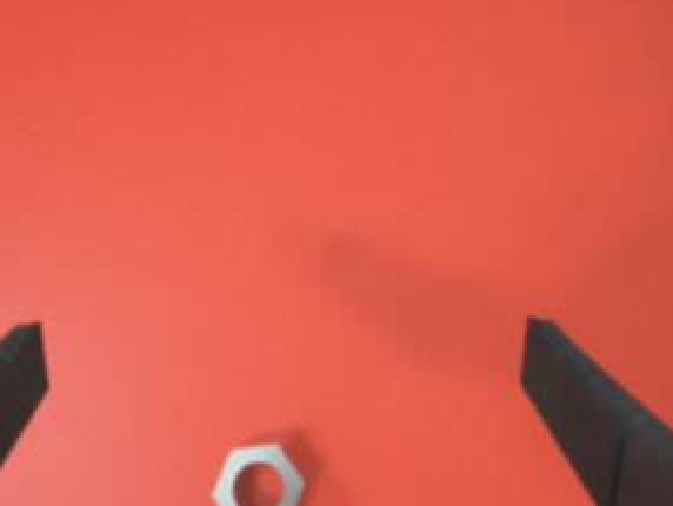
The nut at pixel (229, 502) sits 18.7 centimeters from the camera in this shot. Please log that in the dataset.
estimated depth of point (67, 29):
24.6 centimeters.
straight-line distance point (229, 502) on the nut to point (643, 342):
14 centimeters.
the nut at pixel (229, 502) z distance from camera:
18.7 centimeters.
